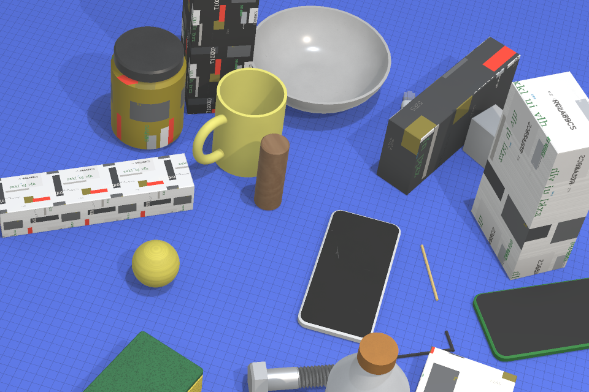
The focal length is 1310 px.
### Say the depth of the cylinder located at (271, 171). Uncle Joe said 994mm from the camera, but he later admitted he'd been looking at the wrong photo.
It's roughly 1255mm from the lens.

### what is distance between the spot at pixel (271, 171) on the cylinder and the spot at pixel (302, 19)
Approximately 257mm.

